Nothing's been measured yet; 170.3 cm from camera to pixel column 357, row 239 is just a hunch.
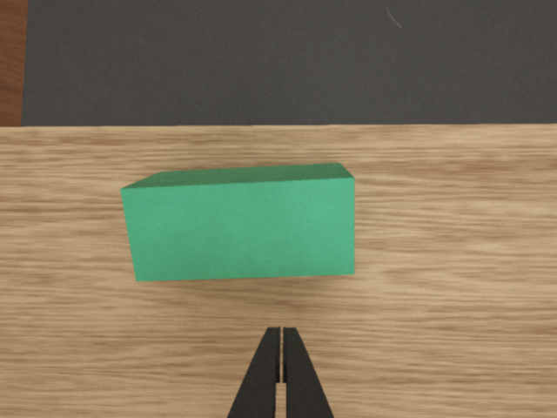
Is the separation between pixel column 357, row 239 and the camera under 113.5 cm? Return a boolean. True
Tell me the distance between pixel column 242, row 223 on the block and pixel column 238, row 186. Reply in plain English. Going straight from pixel column 242, row 223 on the block to pixel column 238, row 186 covers 2.2 cm.
